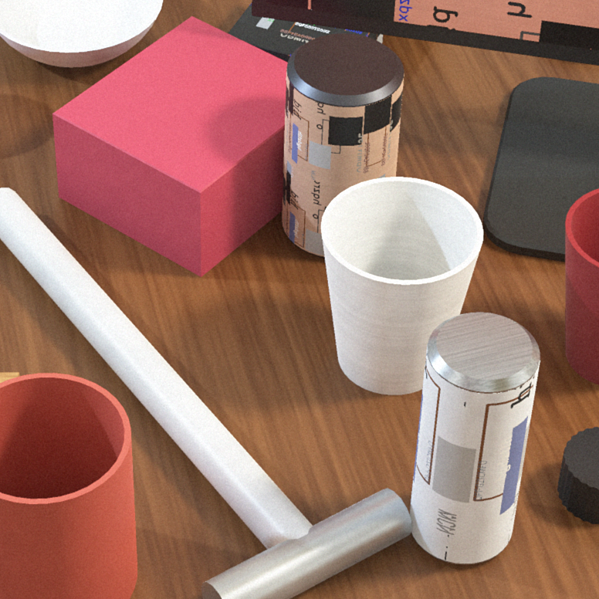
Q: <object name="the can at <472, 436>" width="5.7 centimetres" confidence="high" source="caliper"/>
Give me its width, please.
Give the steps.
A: Physical size = 5.7 cm (your figure)
There's nothing to calculate: the width is 5.7 cm.
